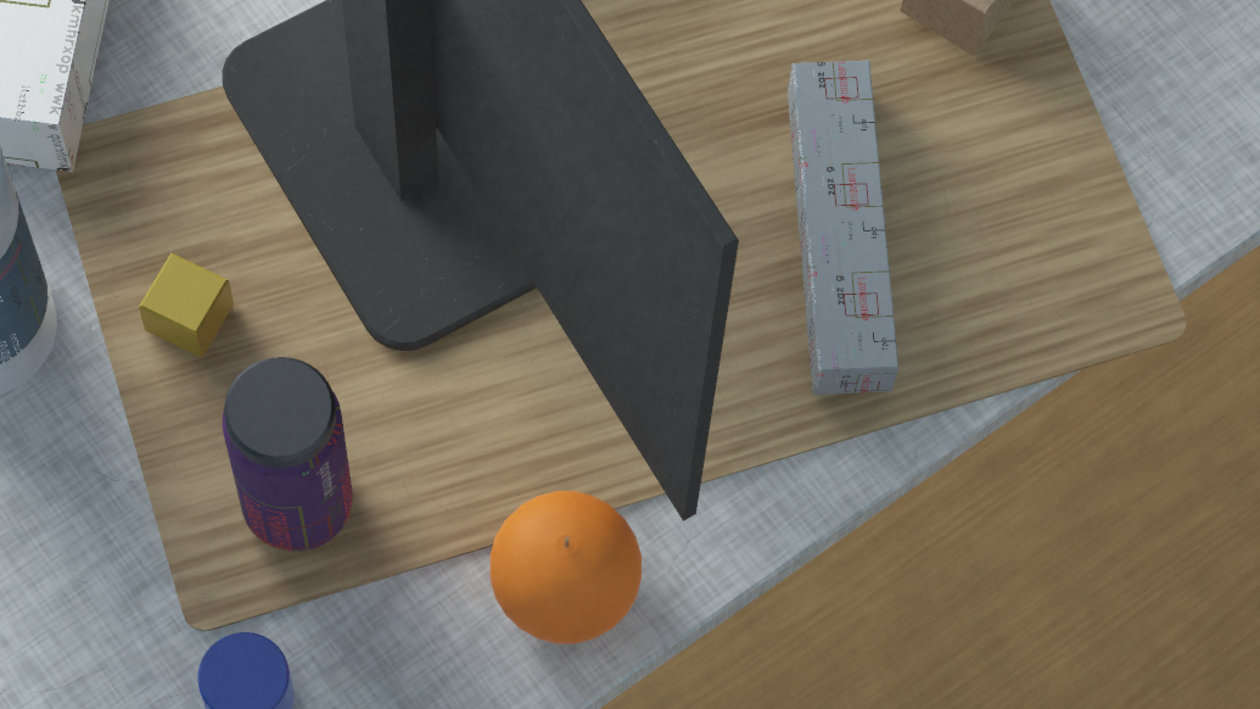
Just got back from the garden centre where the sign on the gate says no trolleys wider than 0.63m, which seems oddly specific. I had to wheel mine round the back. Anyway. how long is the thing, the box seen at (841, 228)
0.2m

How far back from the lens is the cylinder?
1.73m

